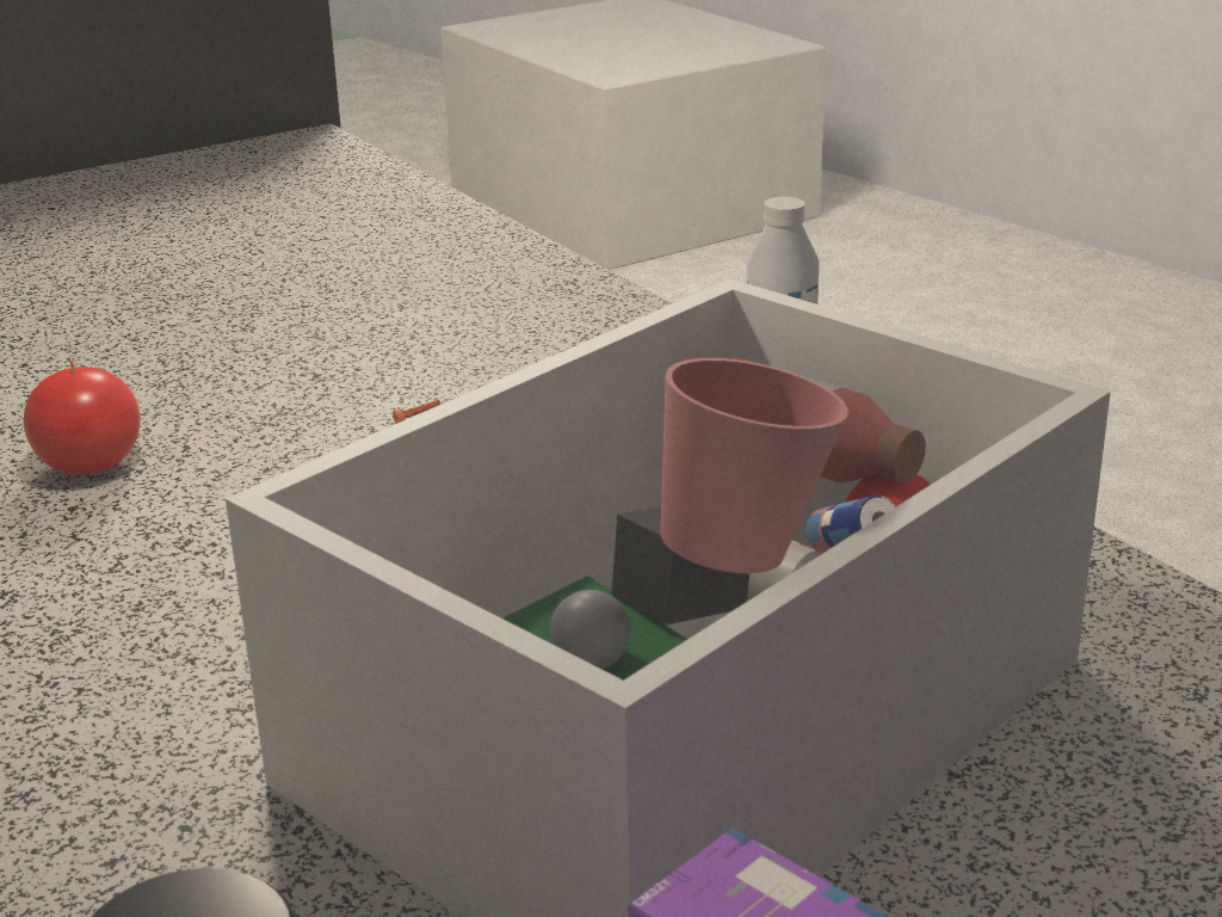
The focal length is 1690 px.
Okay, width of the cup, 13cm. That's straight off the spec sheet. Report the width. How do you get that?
Real span = 13.0 cm (as stated)
So the width is 13.0 cm.
